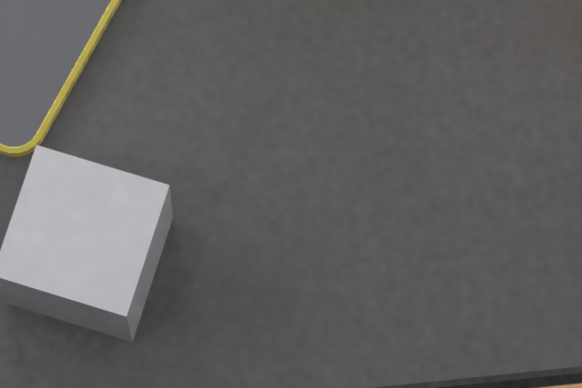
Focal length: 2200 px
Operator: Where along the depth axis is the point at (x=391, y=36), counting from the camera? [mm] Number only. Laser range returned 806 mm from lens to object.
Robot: 806
